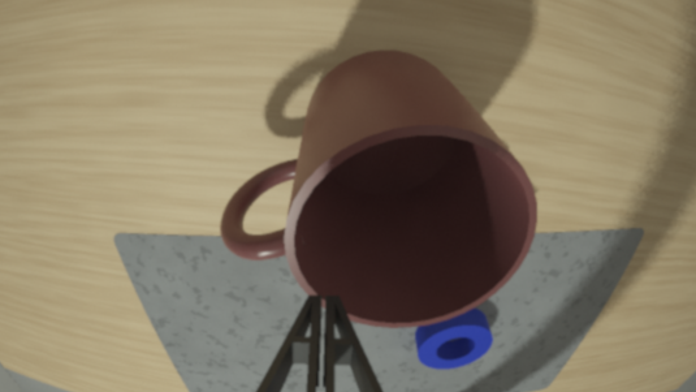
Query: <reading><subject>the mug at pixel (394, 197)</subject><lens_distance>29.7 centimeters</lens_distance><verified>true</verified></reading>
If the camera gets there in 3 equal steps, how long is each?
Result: 9.9 centimeters
